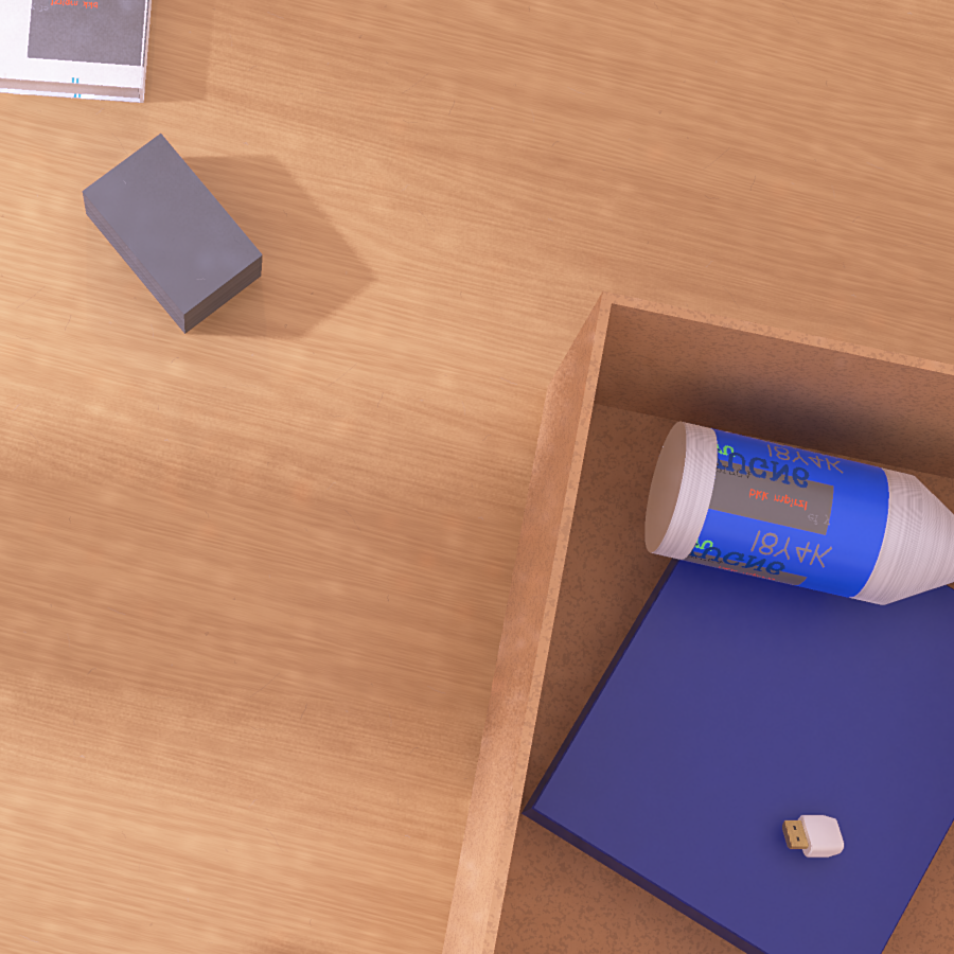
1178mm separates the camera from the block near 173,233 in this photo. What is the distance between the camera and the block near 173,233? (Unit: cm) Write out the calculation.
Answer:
Depth ≈ 117.8 cm (from the question)
So the depth is 117.8 cm.
